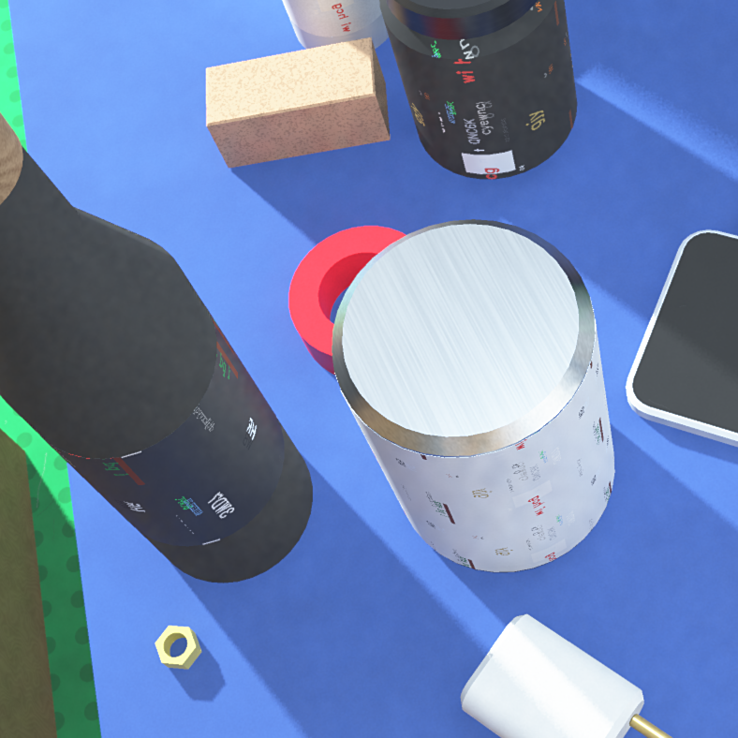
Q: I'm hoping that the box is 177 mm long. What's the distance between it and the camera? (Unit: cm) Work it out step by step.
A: Real size ≈ 6.9 cm
Endpoints: (206, 119), (385, 87)
Apparent size = √((385 − 206)² + (119 − 87)²) = 182 px
Focal length ≈ 1440 px
Distance = focal length × real size / apparent size = 1440 × 6.9 / 182 = 54.6 cm
